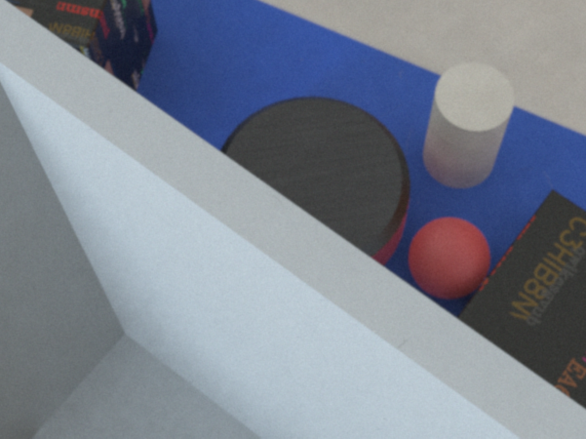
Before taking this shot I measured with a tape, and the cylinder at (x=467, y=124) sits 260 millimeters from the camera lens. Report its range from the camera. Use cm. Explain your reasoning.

Depth = 26.0 cm (your figure)
Answer: 26.0 cm
